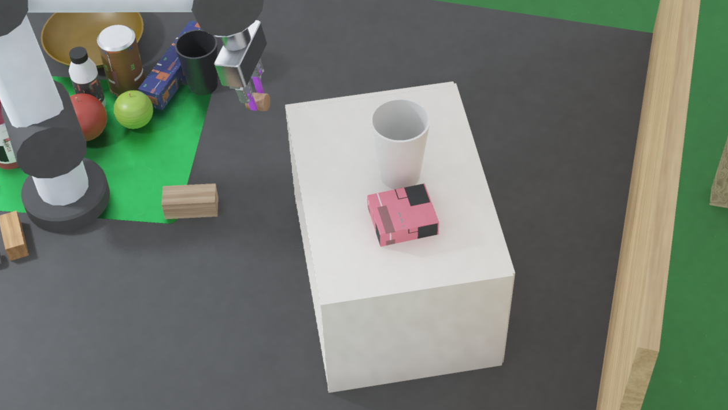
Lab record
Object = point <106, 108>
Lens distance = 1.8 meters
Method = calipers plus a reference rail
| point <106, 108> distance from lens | 1.8 meters |
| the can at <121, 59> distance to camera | 1.7 meters |
